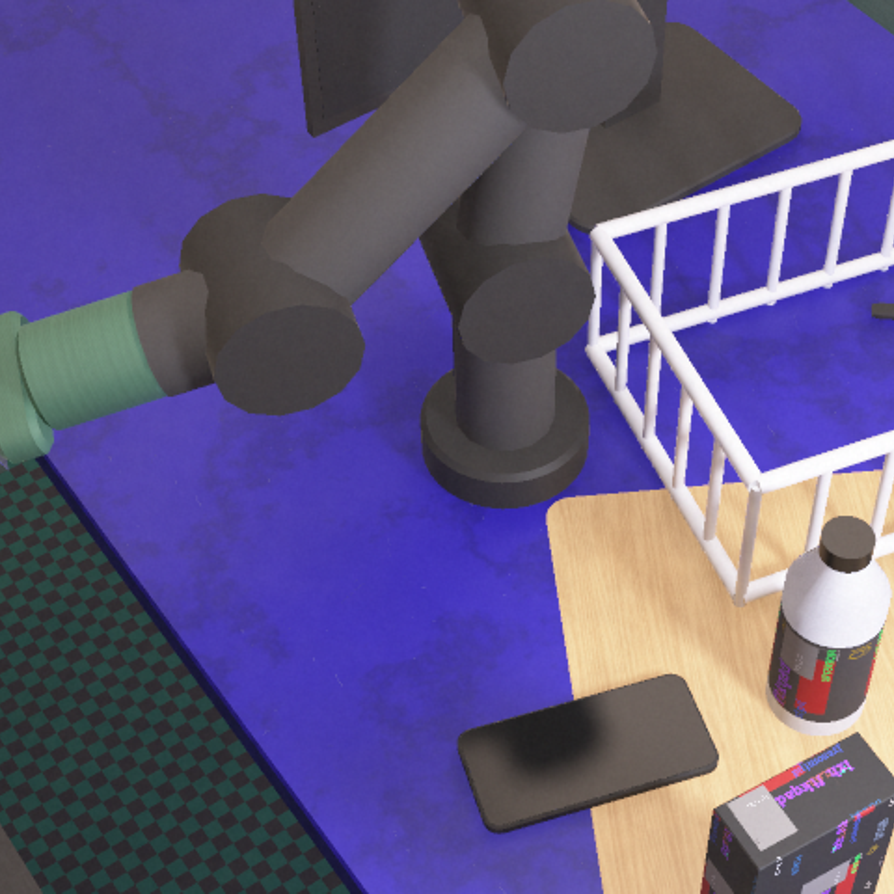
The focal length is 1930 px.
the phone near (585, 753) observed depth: 113.7 cm
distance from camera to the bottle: 107.4 cm
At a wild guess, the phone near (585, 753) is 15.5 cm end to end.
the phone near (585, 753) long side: 14.4 cm
